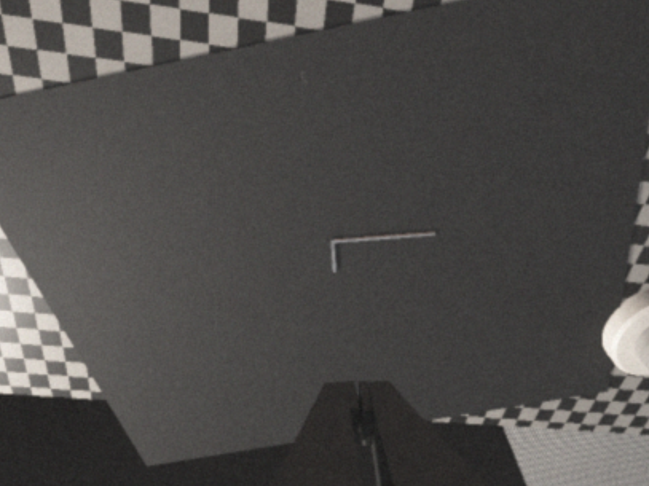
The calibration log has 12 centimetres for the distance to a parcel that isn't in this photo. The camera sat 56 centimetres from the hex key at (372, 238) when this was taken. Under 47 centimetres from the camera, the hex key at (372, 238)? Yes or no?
No
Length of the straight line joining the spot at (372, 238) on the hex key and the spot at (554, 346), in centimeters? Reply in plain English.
I get 29 centimetres.
